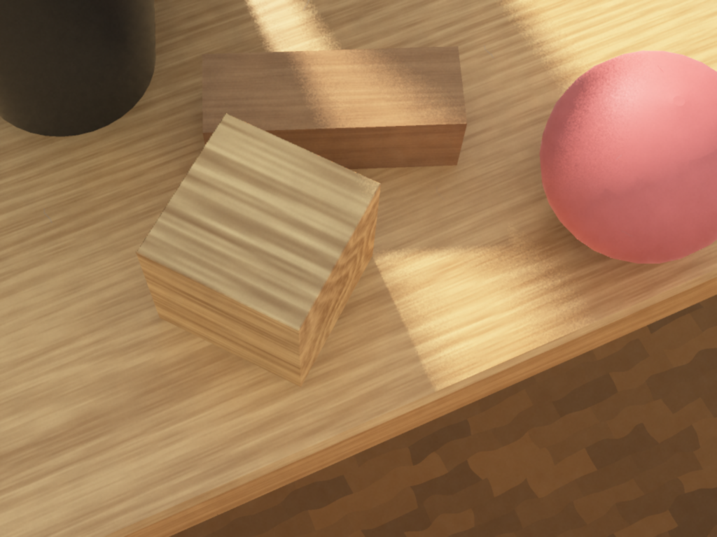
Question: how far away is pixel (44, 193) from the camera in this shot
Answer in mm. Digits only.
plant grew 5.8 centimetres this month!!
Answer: 370

